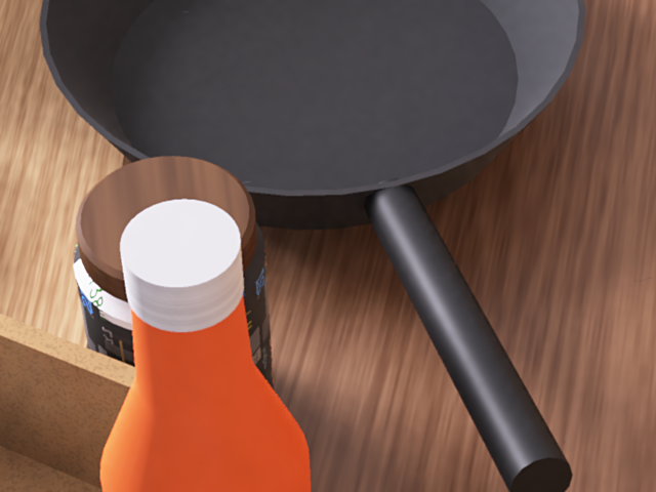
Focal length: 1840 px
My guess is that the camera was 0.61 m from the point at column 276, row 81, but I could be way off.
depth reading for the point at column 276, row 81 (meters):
0.839
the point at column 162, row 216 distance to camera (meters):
0.467
